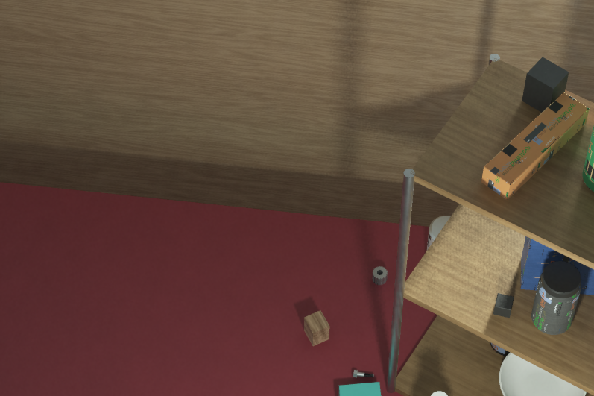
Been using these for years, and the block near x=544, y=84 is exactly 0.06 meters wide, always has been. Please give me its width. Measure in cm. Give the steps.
True size ≈ 6.0 cm, as given
Answer: 6.0 cm
